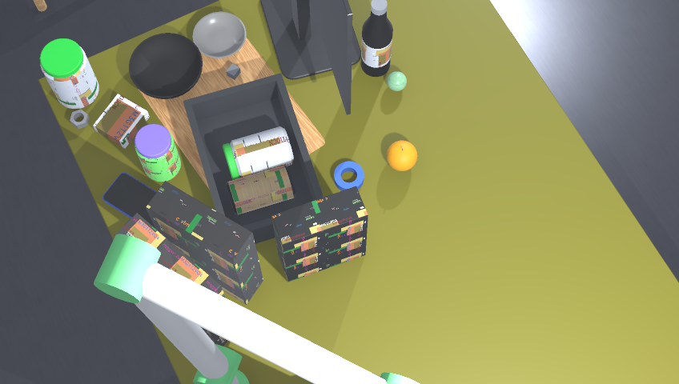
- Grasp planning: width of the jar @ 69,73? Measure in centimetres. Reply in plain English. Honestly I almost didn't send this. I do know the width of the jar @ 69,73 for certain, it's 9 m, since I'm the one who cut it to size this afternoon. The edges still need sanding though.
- That 9 m doesn't fit this picture. I'd estimate 9 centimeters.
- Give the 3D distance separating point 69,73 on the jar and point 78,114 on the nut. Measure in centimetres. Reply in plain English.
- Estimated: 13 centimeters.
